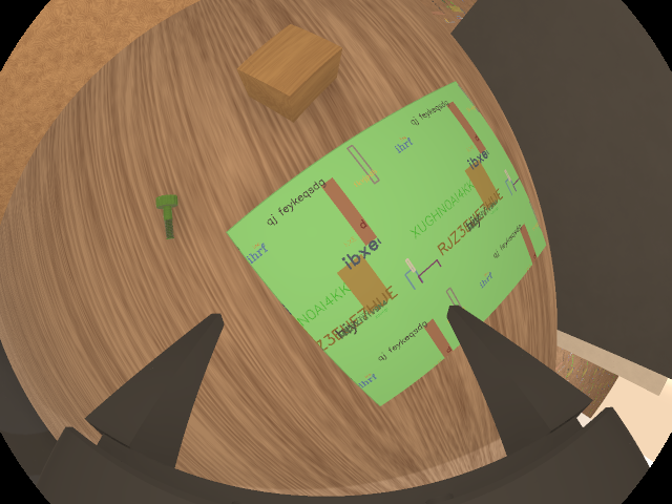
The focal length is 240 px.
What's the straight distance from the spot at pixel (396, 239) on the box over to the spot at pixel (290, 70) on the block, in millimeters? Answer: About 133 mm.
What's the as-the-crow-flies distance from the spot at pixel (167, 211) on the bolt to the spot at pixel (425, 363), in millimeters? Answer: About 221 mm.
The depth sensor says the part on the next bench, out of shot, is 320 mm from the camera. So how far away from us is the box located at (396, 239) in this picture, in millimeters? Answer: About 130 mm.
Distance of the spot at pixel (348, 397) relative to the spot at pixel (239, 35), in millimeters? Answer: About 373 mm.
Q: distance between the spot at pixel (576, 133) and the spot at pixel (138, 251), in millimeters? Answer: About 733 mm.
